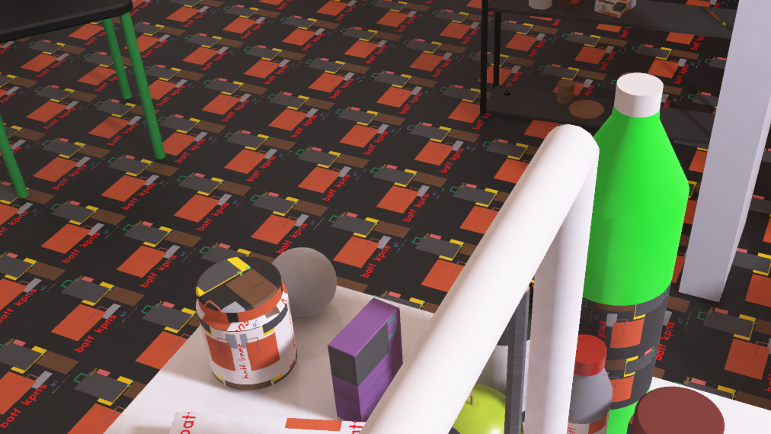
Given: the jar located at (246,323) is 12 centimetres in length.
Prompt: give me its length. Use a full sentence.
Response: The true length of the jar located at (246,323), not its pixel size, is 12 centimetres.

